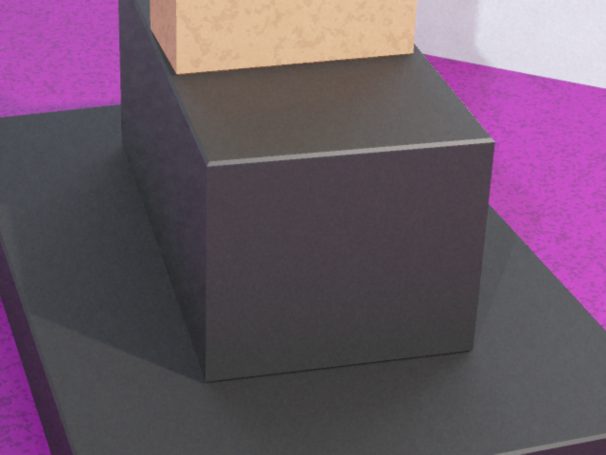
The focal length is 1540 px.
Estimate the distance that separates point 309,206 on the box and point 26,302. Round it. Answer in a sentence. A string stretched from point 309,206 on the box to point 26,302 would measure 9 cm.
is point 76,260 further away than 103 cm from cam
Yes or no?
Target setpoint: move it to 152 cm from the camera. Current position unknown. no
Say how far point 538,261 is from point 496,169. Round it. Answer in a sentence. The distance from point 538,261 to point 496,169 is 11 cm.
